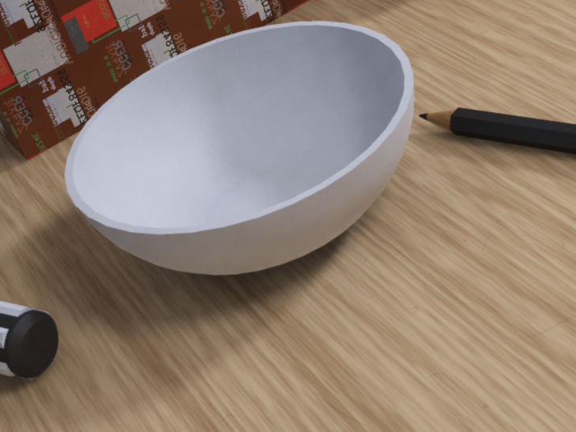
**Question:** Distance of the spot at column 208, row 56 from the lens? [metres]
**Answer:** 0.476 m.

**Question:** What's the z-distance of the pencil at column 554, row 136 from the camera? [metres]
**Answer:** 0.423 m.

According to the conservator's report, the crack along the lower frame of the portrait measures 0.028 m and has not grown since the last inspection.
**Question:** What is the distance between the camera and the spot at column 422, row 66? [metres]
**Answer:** 0.503 m.

